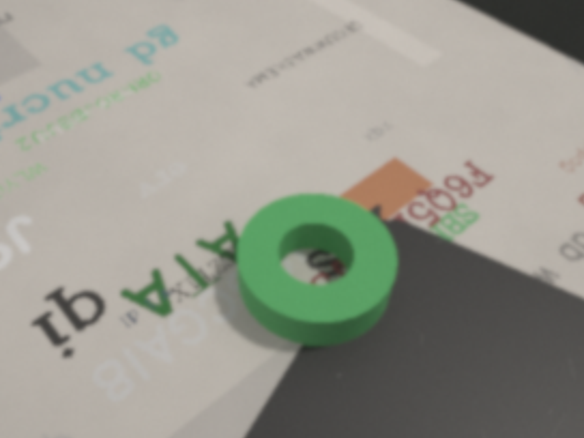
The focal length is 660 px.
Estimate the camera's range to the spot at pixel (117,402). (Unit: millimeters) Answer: 254
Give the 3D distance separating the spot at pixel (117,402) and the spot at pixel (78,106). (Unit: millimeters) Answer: 180
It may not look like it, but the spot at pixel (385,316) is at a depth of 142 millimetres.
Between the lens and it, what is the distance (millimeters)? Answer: 142
